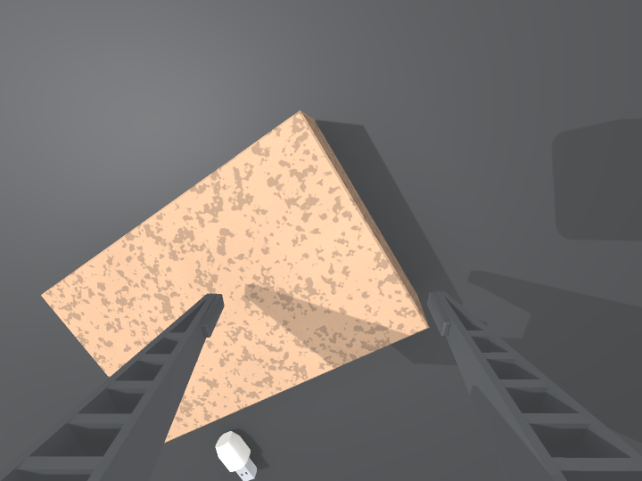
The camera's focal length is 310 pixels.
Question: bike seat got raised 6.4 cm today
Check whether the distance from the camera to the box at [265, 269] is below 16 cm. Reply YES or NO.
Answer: YES

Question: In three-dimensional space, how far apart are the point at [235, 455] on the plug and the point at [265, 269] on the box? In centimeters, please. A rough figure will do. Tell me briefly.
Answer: approx 13 cm

